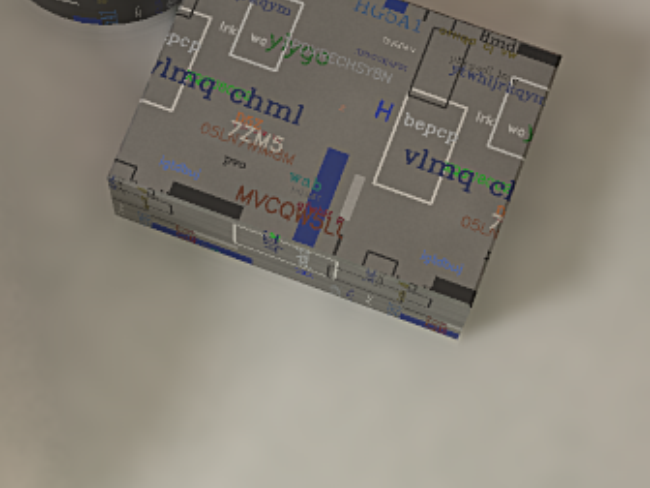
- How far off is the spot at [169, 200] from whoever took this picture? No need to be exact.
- 42 centimeters
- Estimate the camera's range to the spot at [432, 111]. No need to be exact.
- 43 centimeters
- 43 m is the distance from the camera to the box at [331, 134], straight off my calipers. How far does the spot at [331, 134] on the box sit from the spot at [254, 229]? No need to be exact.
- 3 centimeters
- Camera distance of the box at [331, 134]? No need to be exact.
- It looks closer to 43 centimeters, so I'd double-check that 43 m.
